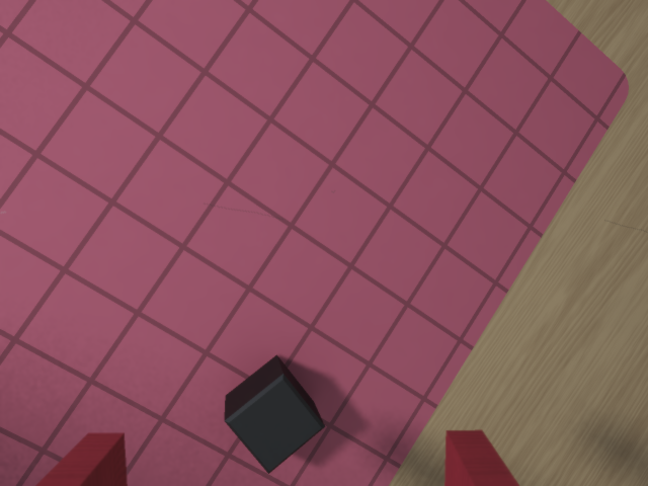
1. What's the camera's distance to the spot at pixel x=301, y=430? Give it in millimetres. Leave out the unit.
199
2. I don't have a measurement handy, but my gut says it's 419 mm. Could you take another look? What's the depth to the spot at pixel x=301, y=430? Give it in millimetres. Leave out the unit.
199
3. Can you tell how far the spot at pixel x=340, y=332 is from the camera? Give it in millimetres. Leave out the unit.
234
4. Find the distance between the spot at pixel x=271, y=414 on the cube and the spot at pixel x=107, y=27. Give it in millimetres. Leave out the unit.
191
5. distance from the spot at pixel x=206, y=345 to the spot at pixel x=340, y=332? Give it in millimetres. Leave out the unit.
69
